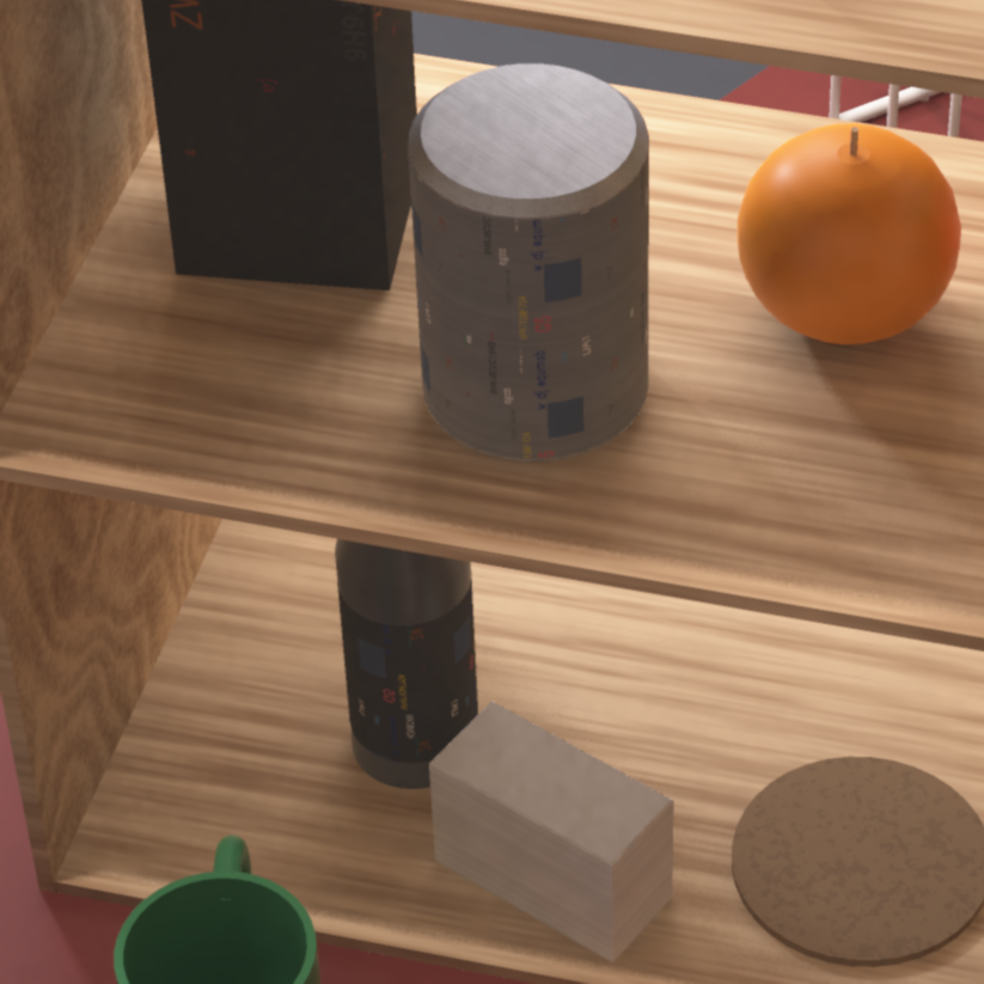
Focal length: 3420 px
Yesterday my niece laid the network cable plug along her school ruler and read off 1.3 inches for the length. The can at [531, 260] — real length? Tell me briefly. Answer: I'd say 5 inches.
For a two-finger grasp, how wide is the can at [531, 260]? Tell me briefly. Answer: Somewhere near 2.9 inches.
